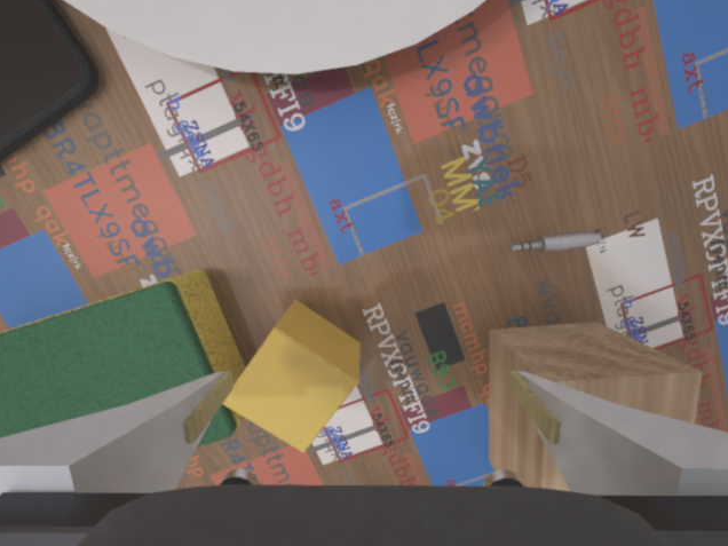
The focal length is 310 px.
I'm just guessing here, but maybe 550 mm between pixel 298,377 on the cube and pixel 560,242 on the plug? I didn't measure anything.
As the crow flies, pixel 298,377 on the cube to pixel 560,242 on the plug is 127 mm.
